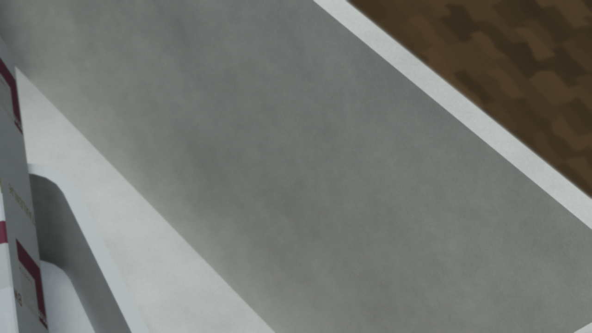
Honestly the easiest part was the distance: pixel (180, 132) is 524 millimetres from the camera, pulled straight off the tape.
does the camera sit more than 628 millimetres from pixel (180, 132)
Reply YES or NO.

NO.

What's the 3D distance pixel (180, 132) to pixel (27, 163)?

Approximately 45 millimetres.

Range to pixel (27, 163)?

Approximately 520 millimetres.

